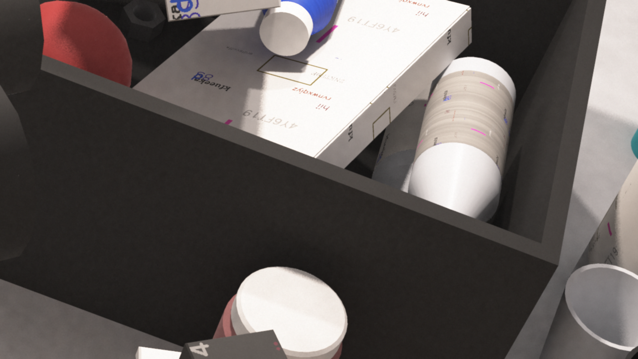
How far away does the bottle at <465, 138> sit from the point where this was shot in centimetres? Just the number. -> 122
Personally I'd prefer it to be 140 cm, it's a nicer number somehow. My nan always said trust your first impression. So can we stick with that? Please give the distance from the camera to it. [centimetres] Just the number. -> 122
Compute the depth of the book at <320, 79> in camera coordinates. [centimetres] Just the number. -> 124
